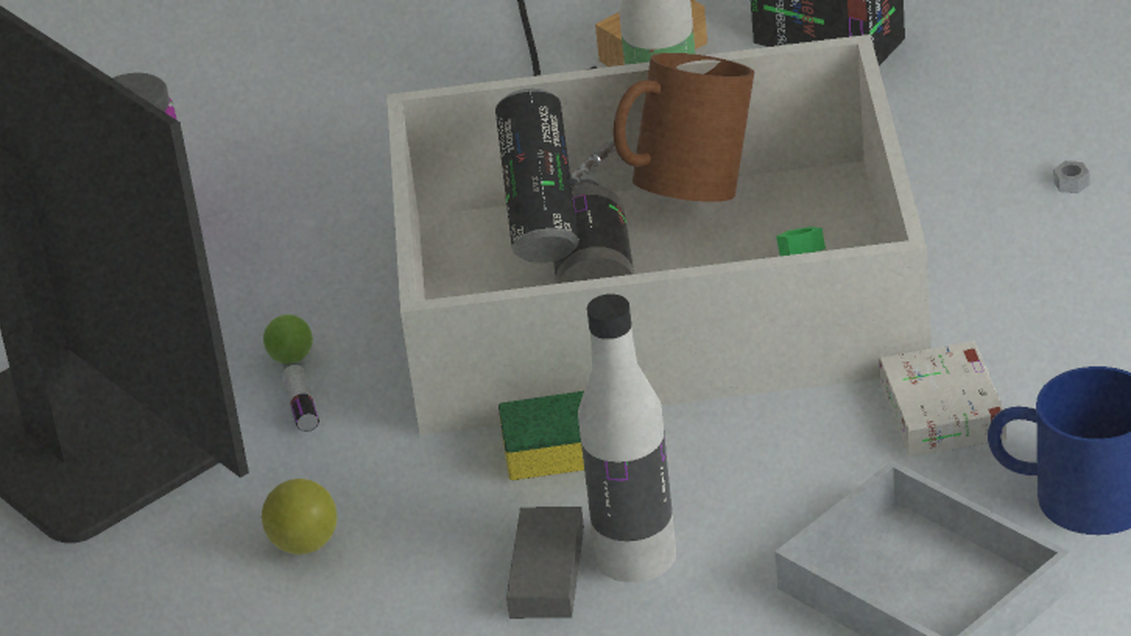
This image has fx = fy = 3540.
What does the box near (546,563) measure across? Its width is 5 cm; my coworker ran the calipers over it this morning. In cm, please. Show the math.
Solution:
Real size = 5.0 cm (given)
There's nothing to calculate: the width is 5.0 cm.
